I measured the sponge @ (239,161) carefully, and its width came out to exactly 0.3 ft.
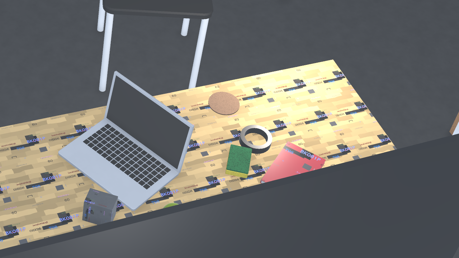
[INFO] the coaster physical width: 0.4 ft
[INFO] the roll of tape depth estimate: 14 ft
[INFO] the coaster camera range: 14.3 ft
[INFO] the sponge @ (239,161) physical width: 0.3 ft
